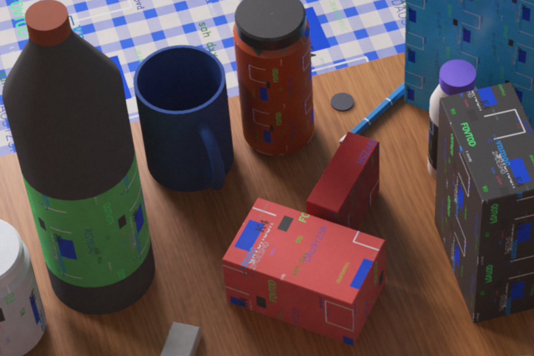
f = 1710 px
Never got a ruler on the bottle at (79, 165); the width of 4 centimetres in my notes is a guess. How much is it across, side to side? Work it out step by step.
Depth: about 129.1 cm
Opposite edges: (21, 171), (133, 141)
Span in the image = sqrt((133 - 21)^2 + (171 - 141)^2) = 116 px
Physical span = depth * span in the image / focal length = 129.1 * 116 / 1710 = 8.8 cm
